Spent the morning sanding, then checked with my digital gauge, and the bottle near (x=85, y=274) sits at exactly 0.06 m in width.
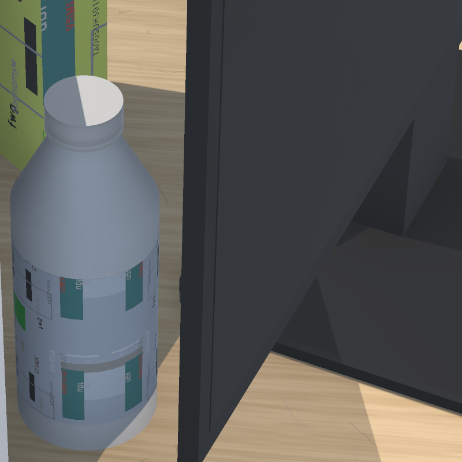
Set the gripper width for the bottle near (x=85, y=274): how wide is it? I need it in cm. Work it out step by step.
Real size ≈ 6.0 cm (given)
No estimate is needed, so the answer is 6.0 cm.
